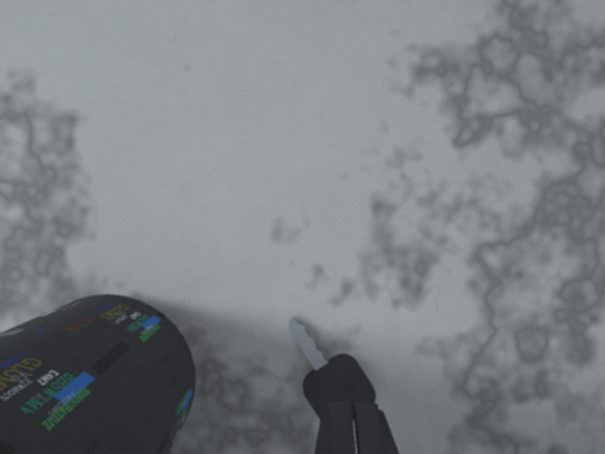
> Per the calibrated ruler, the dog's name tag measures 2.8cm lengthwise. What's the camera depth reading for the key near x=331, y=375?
approximately 18cm
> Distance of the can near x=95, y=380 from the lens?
approximately 11.1cm
